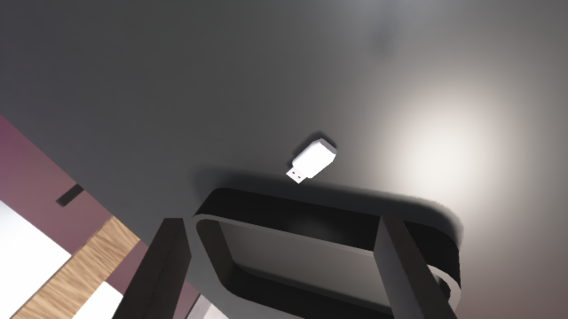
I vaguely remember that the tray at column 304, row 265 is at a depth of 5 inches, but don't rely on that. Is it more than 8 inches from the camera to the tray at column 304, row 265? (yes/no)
yes

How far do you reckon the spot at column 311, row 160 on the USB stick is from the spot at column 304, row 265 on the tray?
5 inches

